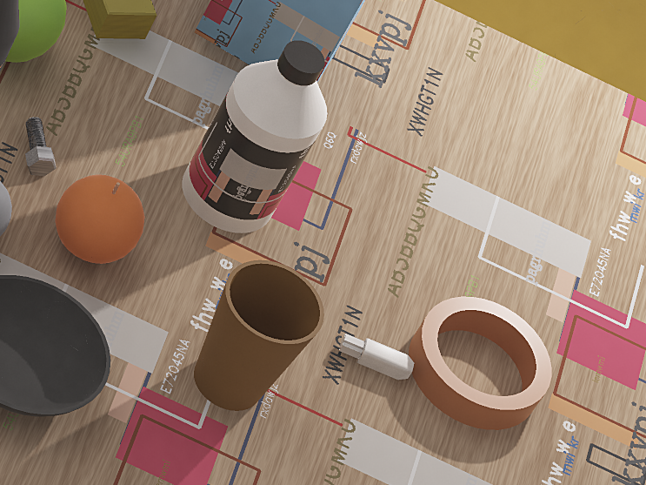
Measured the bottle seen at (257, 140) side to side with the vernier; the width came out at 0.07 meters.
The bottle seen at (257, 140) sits 2.43 meters from the camera.
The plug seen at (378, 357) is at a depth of 2.45 meters.
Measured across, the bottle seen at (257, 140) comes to 0.07 meters.
